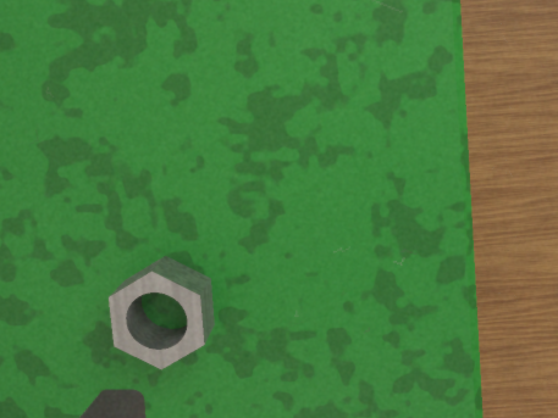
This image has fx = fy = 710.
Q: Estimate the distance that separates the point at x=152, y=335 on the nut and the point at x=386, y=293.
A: 52 millimeters
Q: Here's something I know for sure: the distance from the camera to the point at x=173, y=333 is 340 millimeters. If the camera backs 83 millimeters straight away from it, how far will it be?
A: 423 millimeters
